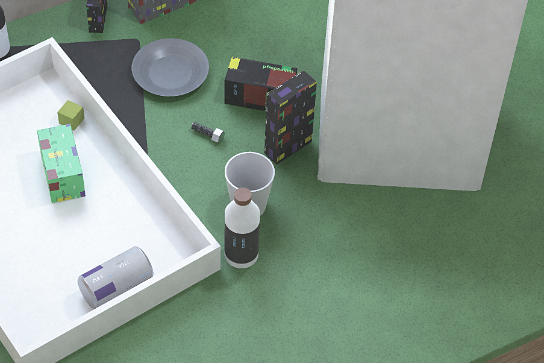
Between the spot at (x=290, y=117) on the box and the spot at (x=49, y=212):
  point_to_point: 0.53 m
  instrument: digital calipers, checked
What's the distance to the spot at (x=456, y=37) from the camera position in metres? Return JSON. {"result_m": 2.54}
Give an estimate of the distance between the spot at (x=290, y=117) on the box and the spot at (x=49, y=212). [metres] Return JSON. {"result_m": 0.53}
